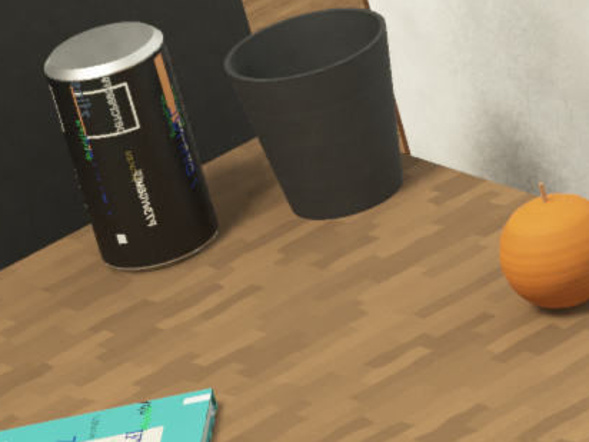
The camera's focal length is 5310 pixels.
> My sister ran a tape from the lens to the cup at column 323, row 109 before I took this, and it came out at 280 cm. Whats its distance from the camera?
It's 280 cm, as stated.
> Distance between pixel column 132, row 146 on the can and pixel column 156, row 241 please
I get 6 cm.
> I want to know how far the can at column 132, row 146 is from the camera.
280 cm from the camera.
